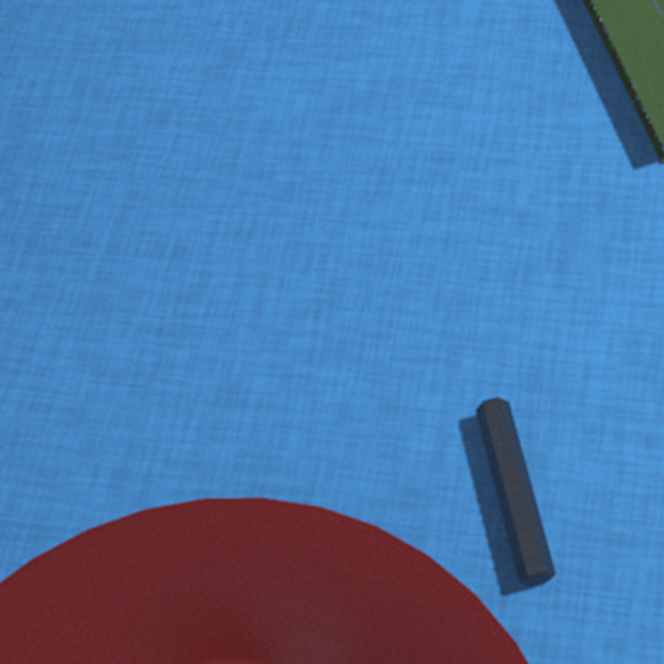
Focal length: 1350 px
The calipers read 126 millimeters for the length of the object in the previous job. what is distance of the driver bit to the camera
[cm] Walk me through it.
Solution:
Actual span: about 5.0 cm
Endpoints: (491, 400), (539, 583)
Span in the image = sqrt((539 - 491)^2 + (583 - 400)^2) = 189 px
Depth = focal length * actual span / span in the image = 1350 * 5.0 / 189 = 35.7 cm
